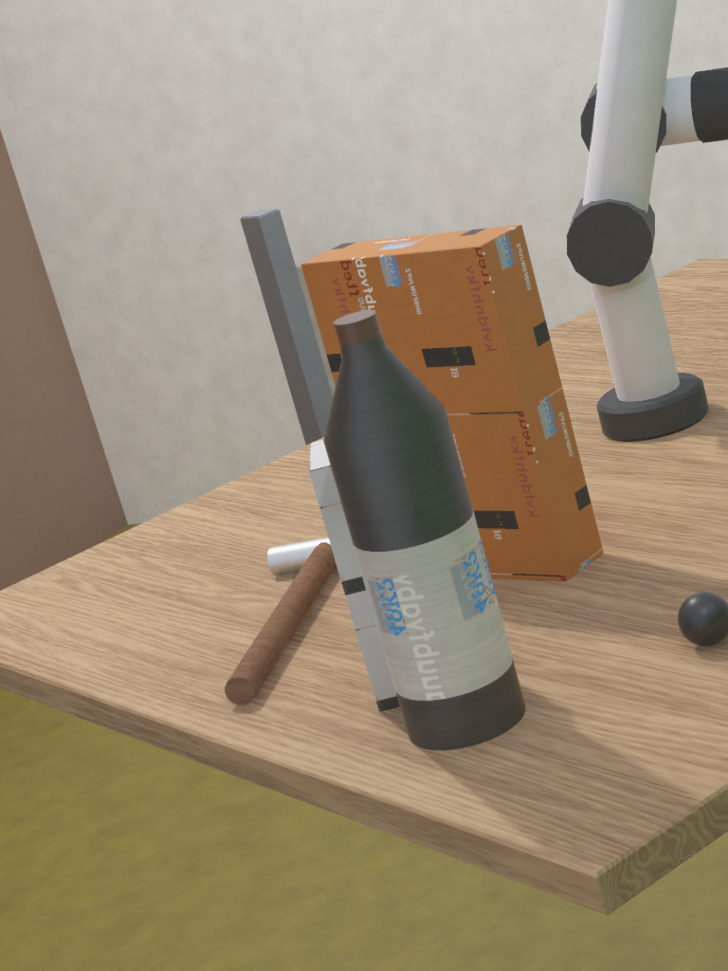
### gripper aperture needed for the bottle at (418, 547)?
Maybe 0.09 meters.

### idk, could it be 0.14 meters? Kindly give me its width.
0.09 meters

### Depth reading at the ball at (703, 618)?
1.46 meters, roughly.

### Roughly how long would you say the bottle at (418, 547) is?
I make the bottle at (418, 547) about 0.32 meters.

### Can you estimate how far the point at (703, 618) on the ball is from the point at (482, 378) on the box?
About 0.3 meters.

